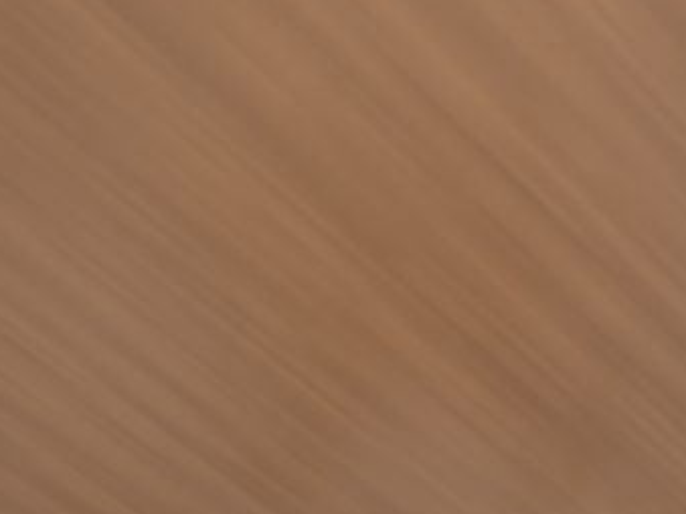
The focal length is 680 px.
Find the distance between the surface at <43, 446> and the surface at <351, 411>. About 2.8 inches, straight-line.
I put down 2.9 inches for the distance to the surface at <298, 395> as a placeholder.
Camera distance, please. Roughly 6 inches.
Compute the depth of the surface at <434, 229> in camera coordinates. About 5.3 inches from the camera.
